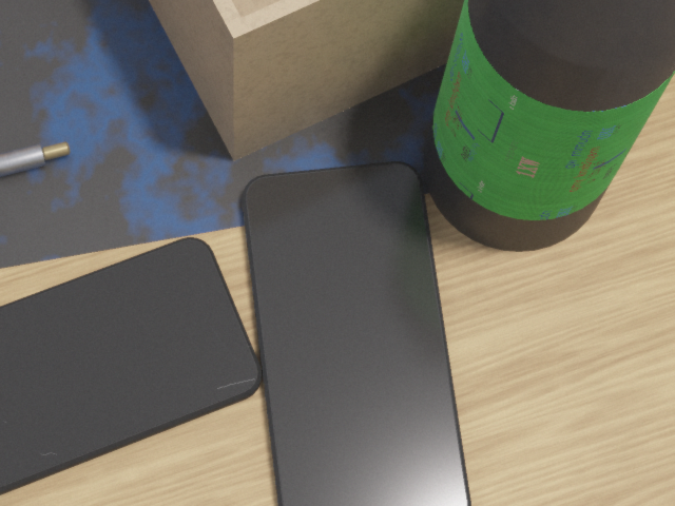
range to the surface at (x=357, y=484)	27 inches
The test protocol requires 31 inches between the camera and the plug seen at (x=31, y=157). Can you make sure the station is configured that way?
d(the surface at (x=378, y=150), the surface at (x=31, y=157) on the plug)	6 inches
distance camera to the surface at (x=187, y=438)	28 inches
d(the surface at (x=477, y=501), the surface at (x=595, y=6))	9 inches
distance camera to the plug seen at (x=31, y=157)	28 inches
